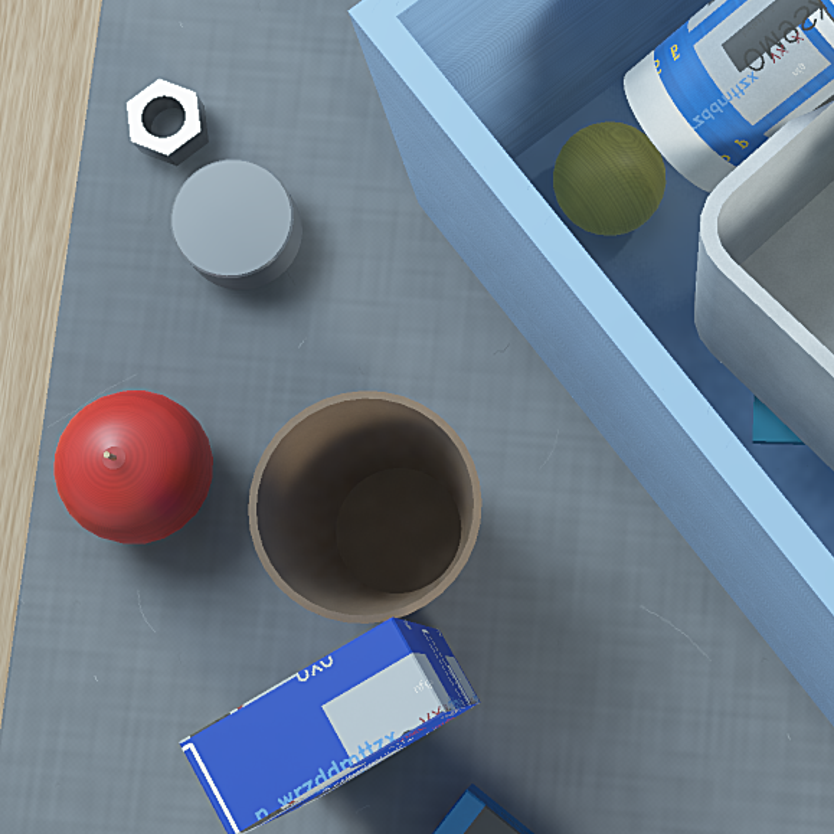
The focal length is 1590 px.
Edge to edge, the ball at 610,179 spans 4.9cm.
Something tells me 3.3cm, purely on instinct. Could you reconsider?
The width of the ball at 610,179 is 4.9cm.
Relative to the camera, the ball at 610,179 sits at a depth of 69cm.
